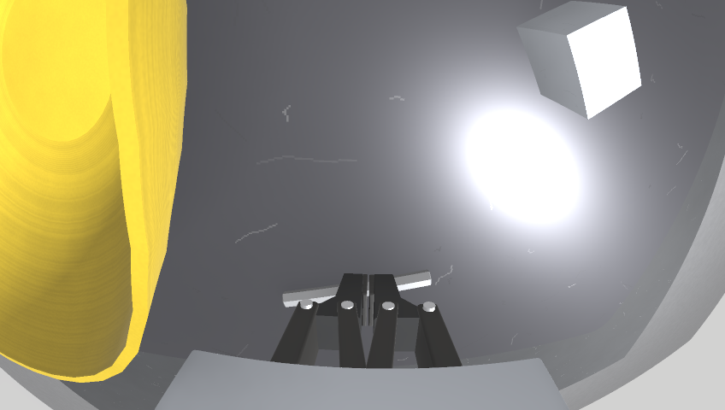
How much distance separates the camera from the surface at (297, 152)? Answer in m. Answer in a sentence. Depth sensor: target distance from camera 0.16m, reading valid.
The depth is 0.16m.
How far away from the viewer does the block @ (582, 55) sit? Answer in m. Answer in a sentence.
It's 0.102m away.
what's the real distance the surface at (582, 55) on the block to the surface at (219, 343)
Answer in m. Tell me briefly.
0.314m
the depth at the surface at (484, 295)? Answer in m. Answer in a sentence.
The camera is 0.238m from the surface at (484, 295).
